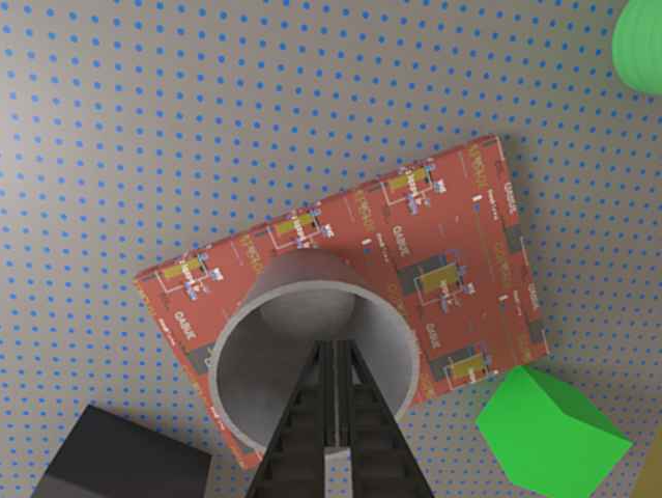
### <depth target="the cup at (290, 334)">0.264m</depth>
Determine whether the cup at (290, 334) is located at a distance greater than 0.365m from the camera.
nope

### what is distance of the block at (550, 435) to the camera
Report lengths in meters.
0.263

